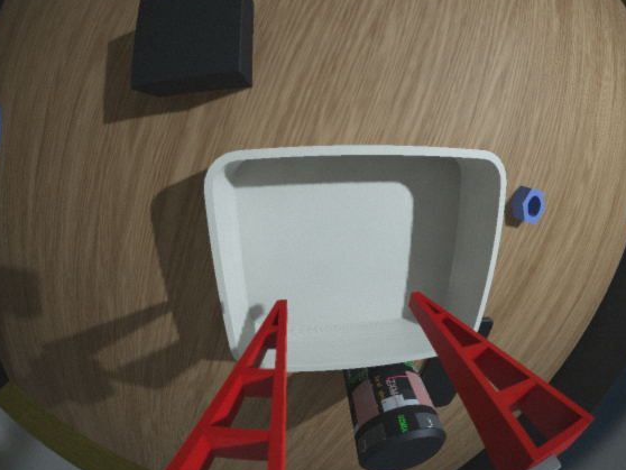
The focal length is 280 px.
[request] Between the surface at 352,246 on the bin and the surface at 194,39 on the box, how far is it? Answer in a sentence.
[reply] It's about 0.191m.
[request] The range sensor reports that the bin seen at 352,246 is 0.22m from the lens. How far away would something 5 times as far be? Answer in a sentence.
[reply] Going by the figure you gave, it's 1.1m.
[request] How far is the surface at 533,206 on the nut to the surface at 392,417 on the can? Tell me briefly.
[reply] 0.232m
